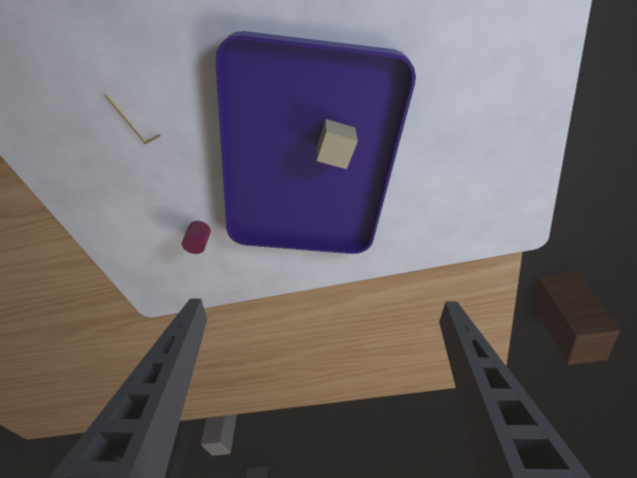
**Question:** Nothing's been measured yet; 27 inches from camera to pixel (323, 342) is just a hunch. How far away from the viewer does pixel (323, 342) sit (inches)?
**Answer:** 22.9 inches

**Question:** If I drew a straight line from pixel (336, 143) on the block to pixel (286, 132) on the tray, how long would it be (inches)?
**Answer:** 2.2 inches

